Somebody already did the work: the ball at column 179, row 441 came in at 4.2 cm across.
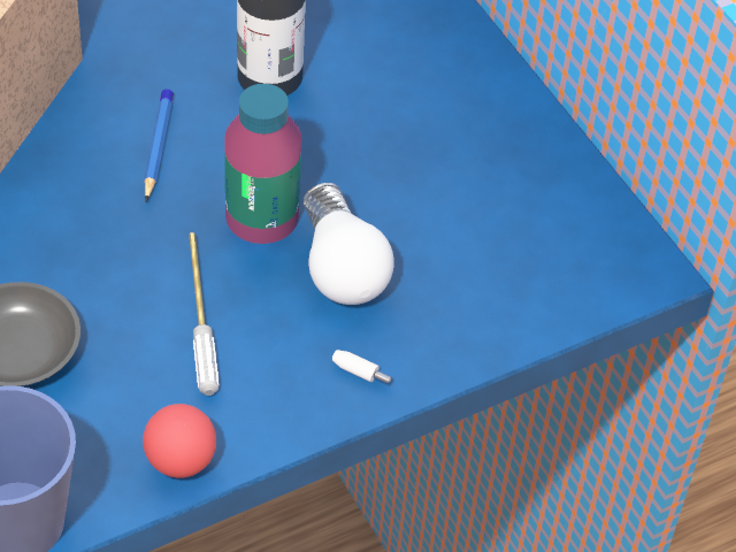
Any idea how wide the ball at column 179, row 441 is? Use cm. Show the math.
True span ≈ 4.2 cm, as given
So the width is 4.2 cm.
